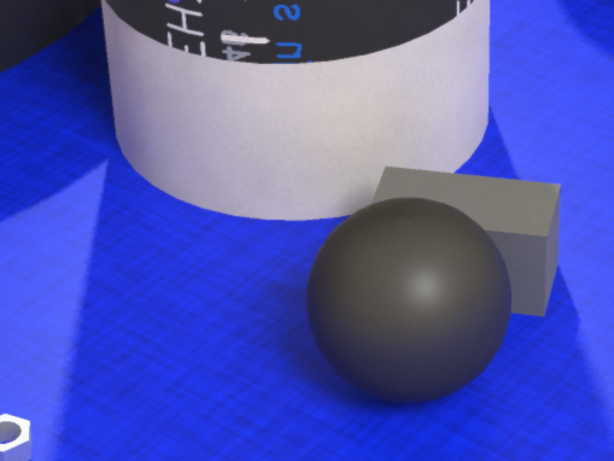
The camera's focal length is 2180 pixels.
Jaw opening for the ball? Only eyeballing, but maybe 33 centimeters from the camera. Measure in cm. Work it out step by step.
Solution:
Depth ≈ 41.4 cm
Edge pixels: (307, 299), (510, 299)
Size in pixels = 510 − 307 = 203 px
Actual size = depth × size in pixels ÷ focal length = 41.4 × 203 ÷ 2180 = 3.9 cm
